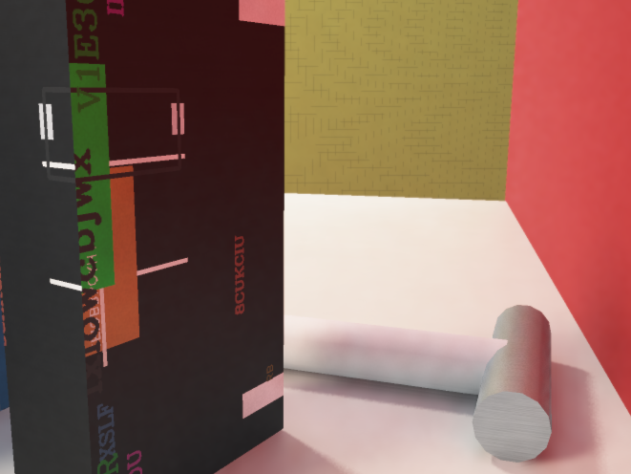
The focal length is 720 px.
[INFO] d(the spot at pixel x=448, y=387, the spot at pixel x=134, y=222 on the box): 6.6 inches
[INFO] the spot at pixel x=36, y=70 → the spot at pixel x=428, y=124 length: 116.6 inches
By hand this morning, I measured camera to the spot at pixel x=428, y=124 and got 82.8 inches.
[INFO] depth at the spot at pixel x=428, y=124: 82.8 inches
